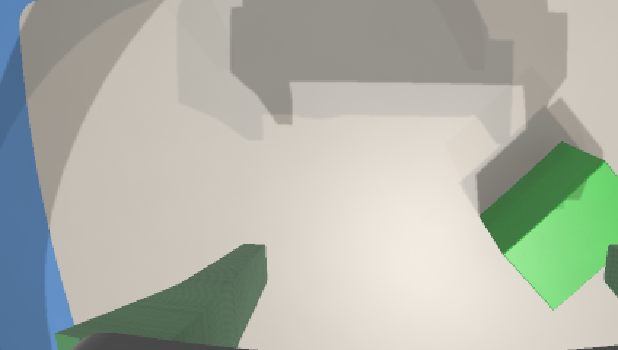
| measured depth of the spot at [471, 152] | 0.22 m. |
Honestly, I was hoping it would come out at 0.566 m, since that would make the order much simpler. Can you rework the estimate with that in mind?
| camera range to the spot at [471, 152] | 0.22 m. |
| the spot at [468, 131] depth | 0.219 m. |
